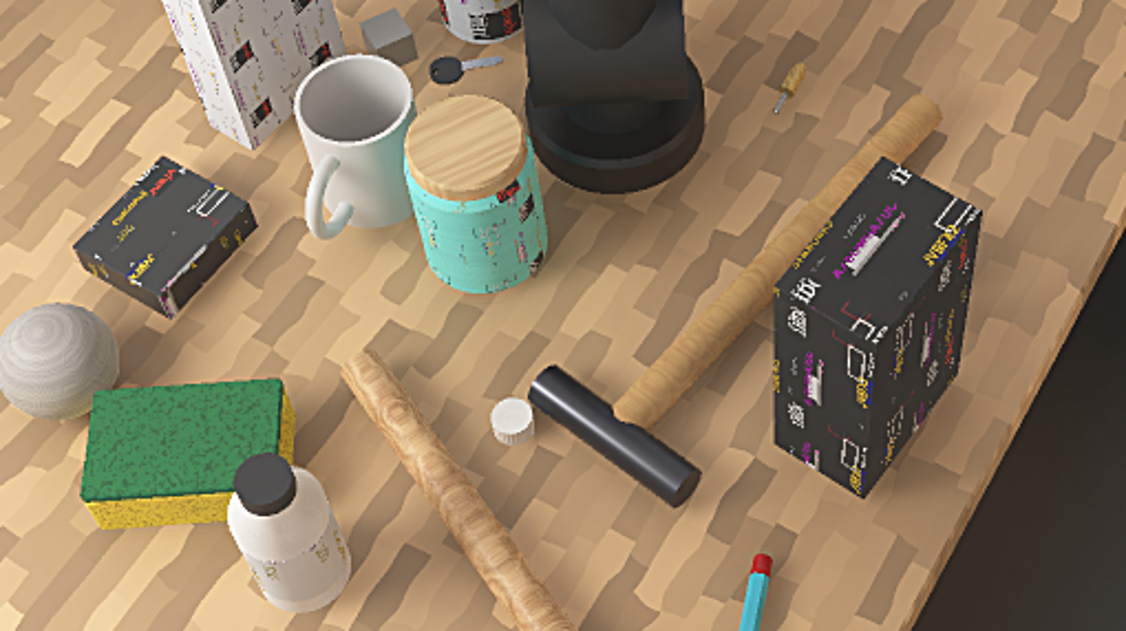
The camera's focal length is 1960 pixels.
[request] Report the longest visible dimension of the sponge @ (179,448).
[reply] It's about 11.2 centimetres long.
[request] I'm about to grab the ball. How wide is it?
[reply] Just about 6.6 centimetres.
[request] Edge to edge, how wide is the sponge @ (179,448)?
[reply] I'd put it at 7.7 centimetres.
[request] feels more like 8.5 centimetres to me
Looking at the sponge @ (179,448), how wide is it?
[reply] That'd be about 7.7 centimetres.
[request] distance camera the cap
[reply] The cap sits about 113.7 centimetres away.
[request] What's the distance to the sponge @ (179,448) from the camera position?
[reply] About 109.5 centimetres.
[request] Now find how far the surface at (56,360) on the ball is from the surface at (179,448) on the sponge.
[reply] Looks like 8.7 centimetres.
